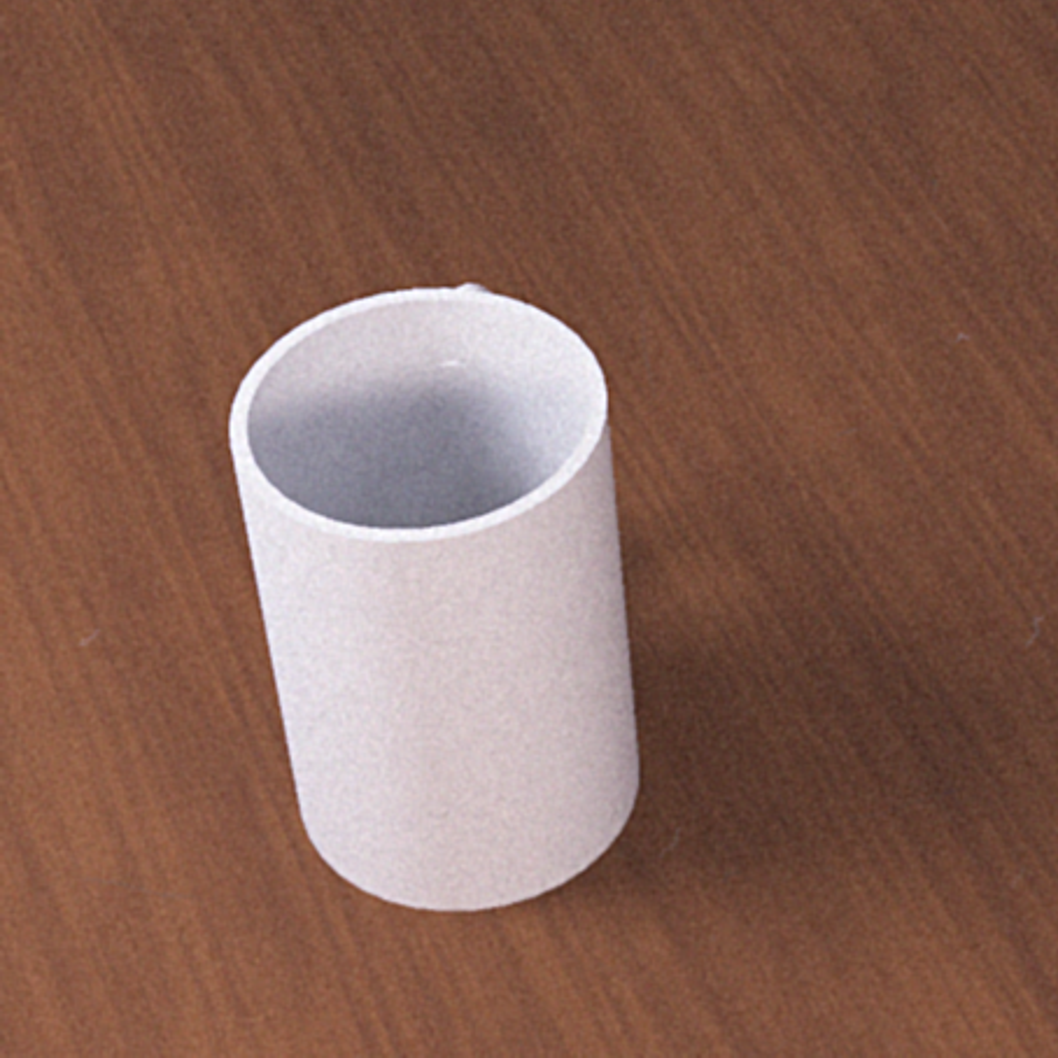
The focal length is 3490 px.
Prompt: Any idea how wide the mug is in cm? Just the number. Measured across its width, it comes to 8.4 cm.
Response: 8.4

